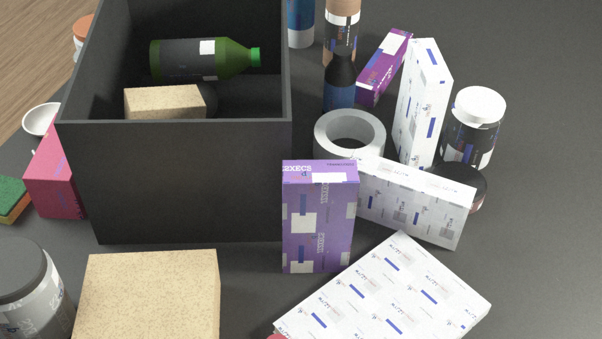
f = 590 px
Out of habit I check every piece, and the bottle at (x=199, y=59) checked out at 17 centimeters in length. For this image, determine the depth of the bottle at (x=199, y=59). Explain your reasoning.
Actual size ≈ 17.0 cm, as given
Opposite edges: (150, 61), (260, 56)
Size in the image = √((260 - 150)² + (61 - 56)²) = 110 px
Distance = focal length × actual size / size in the image = 590 × 17.0 / 110 = 91.2 cm
